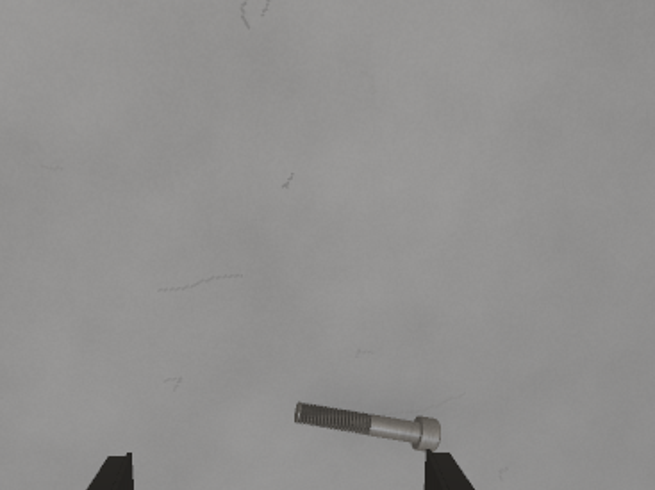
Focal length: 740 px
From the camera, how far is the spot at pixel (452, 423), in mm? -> 208 mm
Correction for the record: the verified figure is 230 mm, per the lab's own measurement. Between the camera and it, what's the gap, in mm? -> 230 mm
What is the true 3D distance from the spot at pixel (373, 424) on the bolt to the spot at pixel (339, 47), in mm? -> 108 mm
